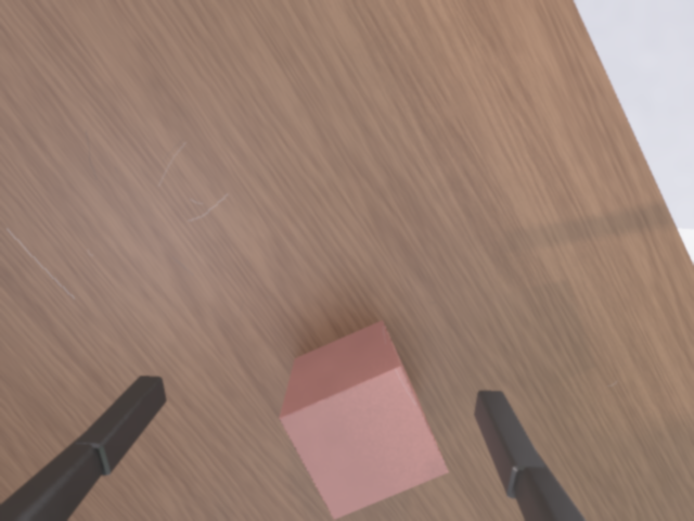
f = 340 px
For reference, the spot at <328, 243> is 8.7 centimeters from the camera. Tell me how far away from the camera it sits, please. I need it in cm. 8.7 centimeters
